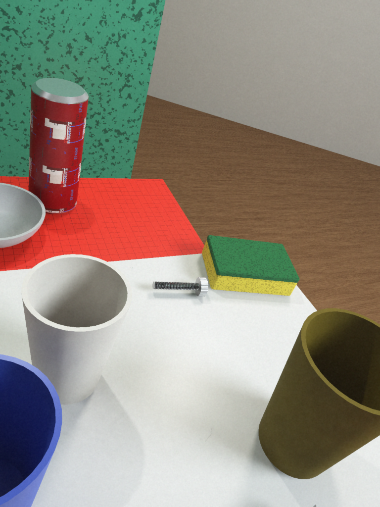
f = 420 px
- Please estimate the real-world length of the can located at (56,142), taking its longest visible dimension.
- 13.9 cm
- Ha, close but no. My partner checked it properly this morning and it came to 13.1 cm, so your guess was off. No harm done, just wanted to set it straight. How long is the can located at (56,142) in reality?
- 13.1 cm
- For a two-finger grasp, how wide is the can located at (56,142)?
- 4.9 cm
